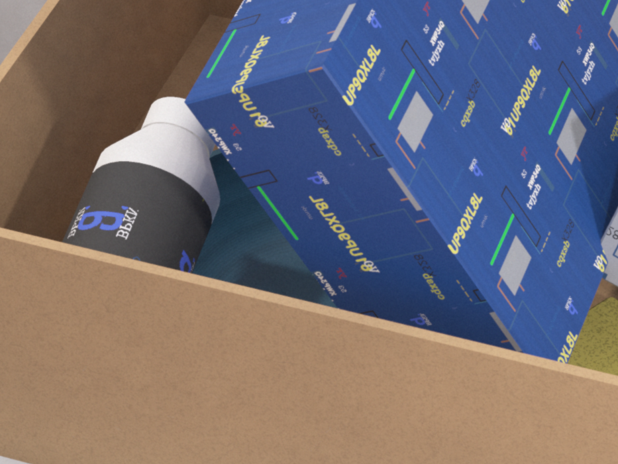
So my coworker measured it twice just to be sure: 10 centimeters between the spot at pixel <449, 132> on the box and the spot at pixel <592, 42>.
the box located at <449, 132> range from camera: 85.1 centimeters.
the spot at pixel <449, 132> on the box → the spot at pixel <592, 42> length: 10 centimeters.
